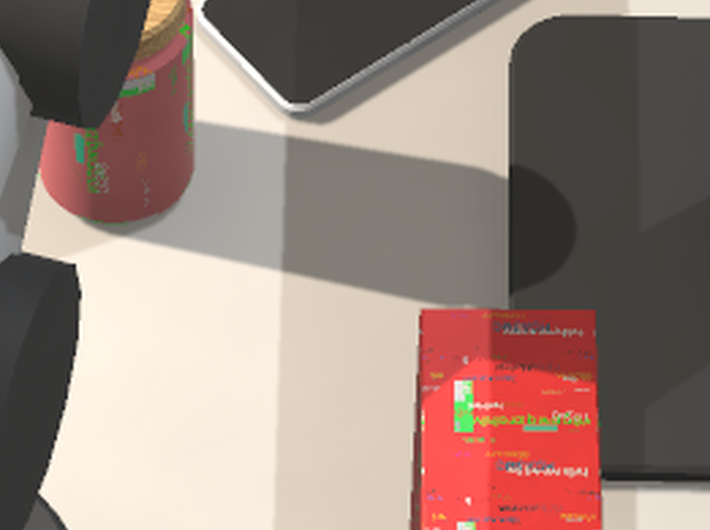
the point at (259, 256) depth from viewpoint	2.16 meters.
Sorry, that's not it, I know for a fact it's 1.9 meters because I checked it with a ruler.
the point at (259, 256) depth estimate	1.9 meters.
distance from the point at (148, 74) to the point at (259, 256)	0.09 meters.
